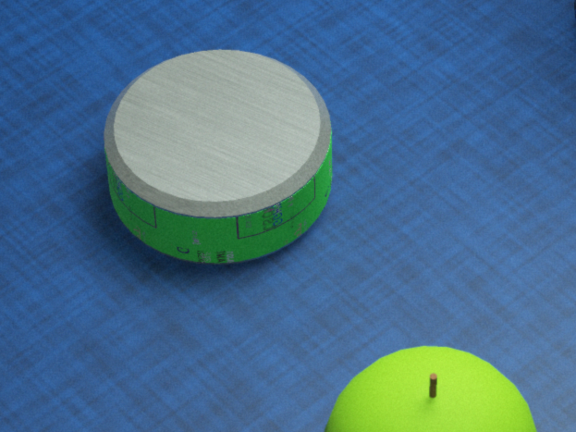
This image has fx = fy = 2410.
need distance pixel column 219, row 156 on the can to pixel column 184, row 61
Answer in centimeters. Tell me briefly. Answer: 5.1 cm
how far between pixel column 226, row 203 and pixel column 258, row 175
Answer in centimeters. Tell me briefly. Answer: 1.7 cm or so.
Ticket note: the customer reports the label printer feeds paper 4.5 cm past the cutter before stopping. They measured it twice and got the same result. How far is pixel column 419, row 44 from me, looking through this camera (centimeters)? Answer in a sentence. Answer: The camera is 97.3 cm from pixel column 419, row 44.
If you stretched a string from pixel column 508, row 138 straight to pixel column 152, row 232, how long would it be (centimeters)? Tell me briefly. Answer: Close to 14.8 cm.
